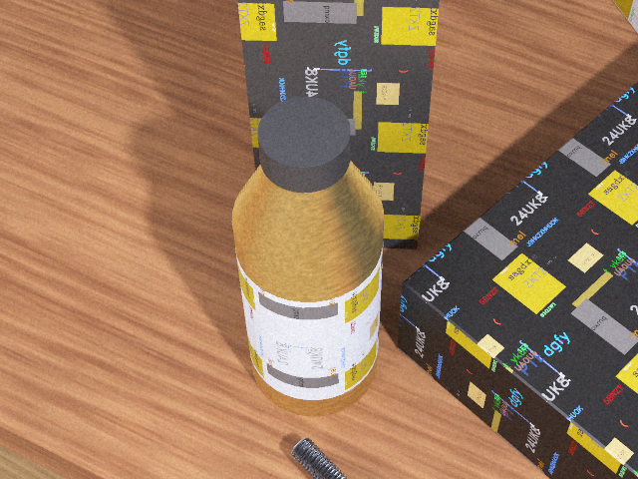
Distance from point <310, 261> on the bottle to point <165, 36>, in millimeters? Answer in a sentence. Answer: The 3D distance between point <310, 261> on the bottle and point <165, 36> comes to 260 millimeters.
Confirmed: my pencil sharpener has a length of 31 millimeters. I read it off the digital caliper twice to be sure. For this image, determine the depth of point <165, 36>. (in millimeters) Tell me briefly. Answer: Point <165, 36> is at a depth of 601 millimeters.
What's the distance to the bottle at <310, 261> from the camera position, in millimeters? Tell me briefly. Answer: The bottle at <310, 261> sits 382 millimeters from the camera.
